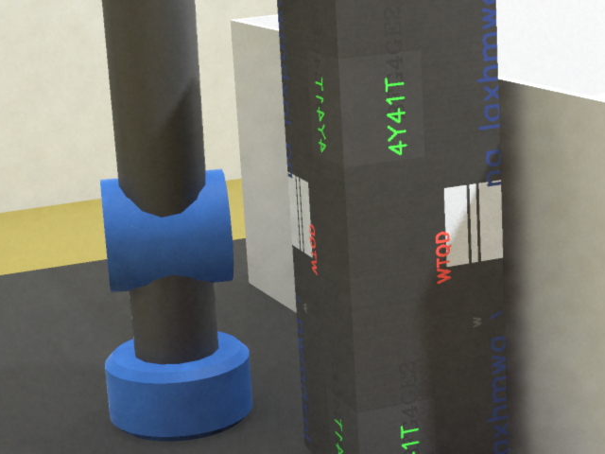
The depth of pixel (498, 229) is 617 millimeters.
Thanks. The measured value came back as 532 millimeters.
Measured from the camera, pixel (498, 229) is 532 millimeters away.
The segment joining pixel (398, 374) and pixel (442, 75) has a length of 109 millimeters.
